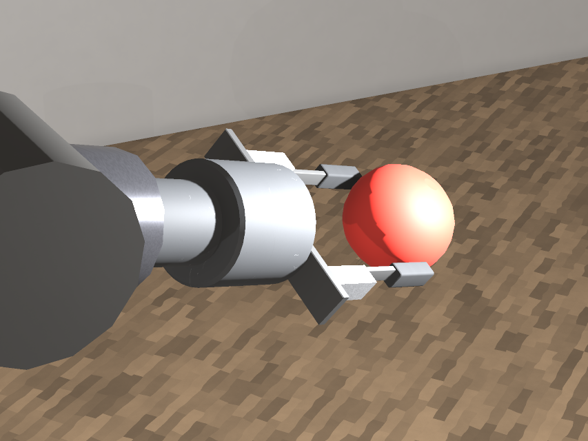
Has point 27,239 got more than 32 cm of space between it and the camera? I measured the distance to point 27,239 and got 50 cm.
yes

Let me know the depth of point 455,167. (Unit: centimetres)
It's 295.4 cm away.

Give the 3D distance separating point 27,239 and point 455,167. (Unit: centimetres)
250.3 cm

